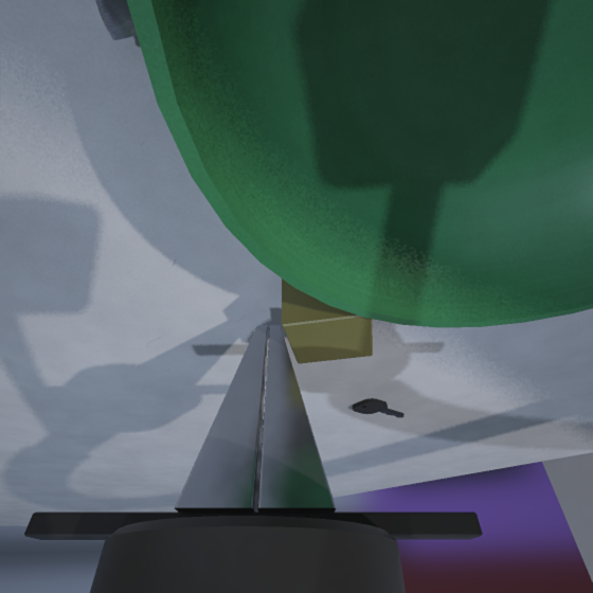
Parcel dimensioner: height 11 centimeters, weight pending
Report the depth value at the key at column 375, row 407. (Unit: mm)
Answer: 271
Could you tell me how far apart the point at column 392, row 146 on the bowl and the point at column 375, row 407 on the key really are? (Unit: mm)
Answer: 220
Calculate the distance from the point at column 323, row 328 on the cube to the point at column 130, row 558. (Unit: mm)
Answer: 79
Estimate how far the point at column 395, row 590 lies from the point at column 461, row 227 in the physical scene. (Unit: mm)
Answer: 97
